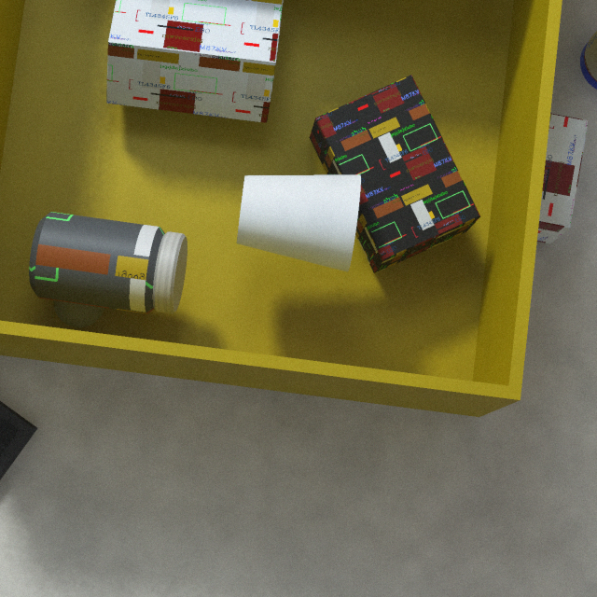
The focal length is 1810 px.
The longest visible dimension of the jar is 0.4 feet.
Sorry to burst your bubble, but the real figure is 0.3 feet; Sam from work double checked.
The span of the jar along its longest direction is 0.3 feet.
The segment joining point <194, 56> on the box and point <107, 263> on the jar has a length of 0.4 feet.
